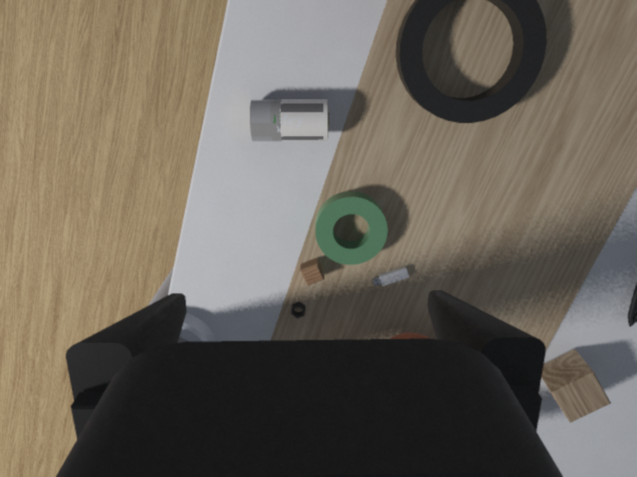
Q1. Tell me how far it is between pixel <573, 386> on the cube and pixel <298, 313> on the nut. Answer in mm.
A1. About 261 millimeters

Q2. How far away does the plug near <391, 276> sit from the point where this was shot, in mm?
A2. About 485 millimeters

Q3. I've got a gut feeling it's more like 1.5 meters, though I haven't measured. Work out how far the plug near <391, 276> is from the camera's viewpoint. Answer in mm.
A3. About 485 millimeters

